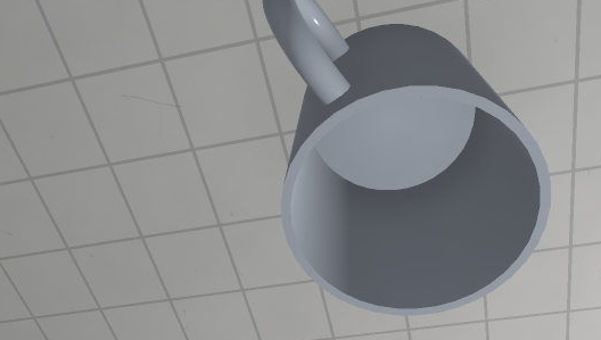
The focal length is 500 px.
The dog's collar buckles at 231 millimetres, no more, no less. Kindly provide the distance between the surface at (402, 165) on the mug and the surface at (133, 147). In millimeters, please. approx 129 millimetres
